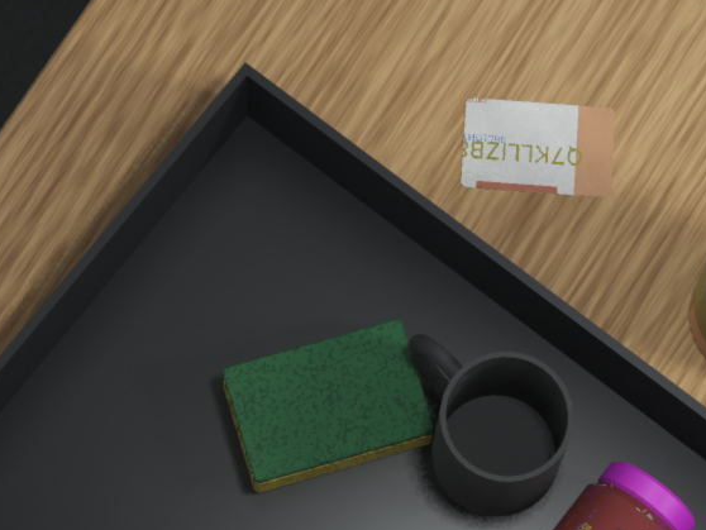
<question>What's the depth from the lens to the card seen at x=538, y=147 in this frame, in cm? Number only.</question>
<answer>202</answer>
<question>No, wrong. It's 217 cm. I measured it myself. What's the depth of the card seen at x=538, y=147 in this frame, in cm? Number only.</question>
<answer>217</answer>
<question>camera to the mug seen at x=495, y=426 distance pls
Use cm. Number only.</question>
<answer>211</answer>
